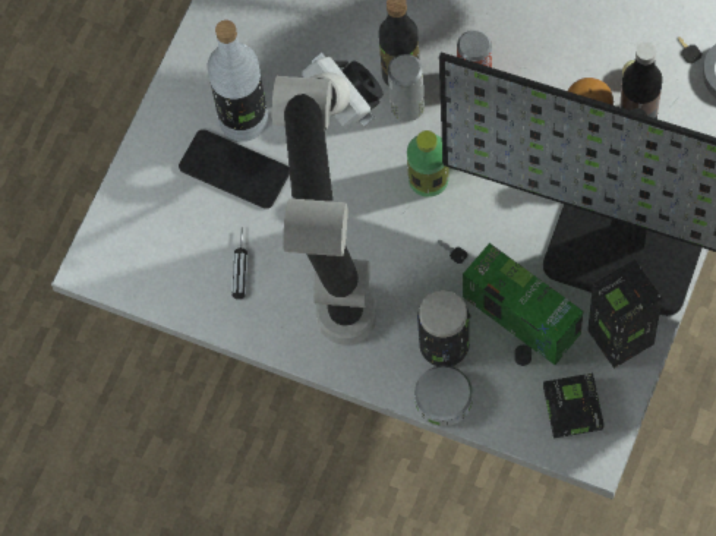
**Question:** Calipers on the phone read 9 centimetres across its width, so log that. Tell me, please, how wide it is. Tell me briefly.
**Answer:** 9 centimetres

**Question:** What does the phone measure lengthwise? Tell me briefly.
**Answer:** It's 19 centimetres long.

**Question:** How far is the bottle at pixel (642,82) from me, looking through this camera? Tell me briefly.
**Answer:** Depth: 445 centimetres.

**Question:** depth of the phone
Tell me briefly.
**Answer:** The depth is 459 centimetres.

